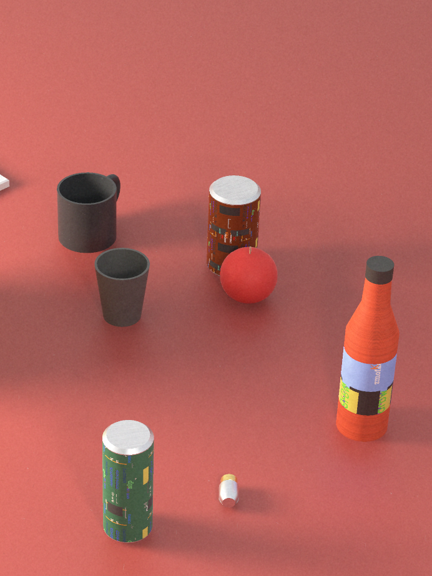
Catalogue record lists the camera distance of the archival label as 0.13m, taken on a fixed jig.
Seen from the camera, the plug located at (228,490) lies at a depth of 1.78m.
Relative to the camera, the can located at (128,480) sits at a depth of 1.69m.
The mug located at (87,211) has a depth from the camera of 2.13m.
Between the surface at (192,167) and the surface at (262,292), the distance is 0.35m.
